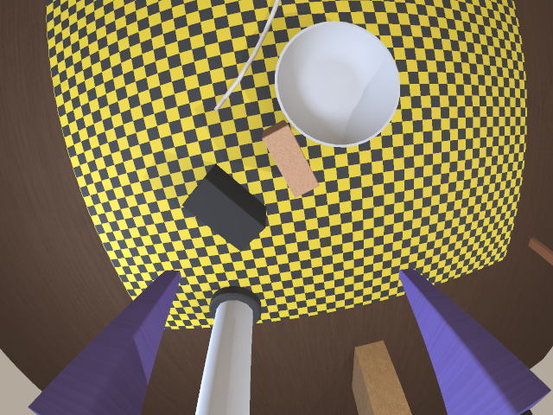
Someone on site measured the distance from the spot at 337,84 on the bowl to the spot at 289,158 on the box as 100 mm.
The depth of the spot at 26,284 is 978 mm.
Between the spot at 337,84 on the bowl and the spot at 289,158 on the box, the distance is 100 mm.
